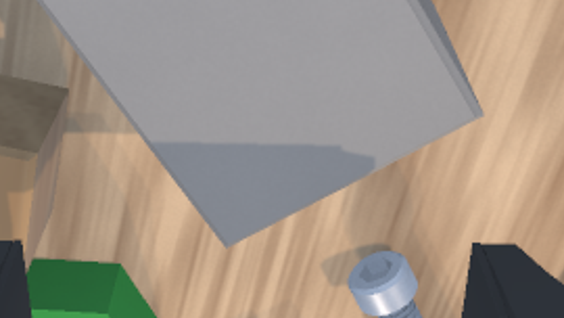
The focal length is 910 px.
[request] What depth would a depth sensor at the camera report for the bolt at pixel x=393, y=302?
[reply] about 21.8 cm
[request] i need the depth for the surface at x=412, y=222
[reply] about 22.6 cm
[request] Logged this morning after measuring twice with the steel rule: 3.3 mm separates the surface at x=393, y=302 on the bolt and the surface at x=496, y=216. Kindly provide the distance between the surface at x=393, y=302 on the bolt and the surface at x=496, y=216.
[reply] Roughly 3.3 cm. The 3.3 mm figure must have the wrong number or unit.
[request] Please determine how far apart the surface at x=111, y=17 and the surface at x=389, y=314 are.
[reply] about 11.5 cm
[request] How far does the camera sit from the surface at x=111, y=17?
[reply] about 14.1 cm
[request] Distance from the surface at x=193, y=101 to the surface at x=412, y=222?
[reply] about 9.4 cm
